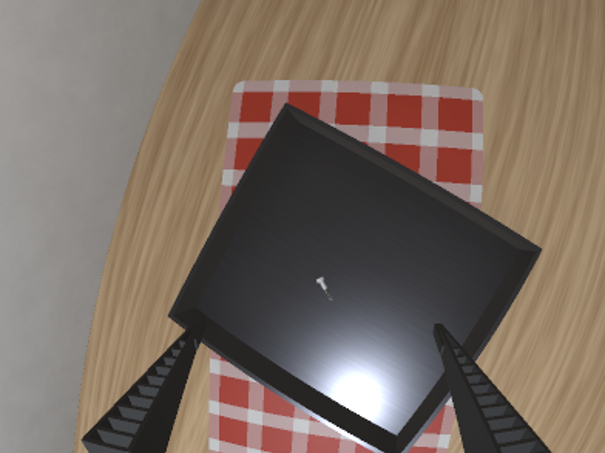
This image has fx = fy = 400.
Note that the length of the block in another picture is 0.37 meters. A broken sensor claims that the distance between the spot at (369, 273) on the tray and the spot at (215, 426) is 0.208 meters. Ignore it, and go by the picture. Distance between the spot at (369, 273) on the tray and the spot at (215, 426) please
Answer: about 0.241 meters
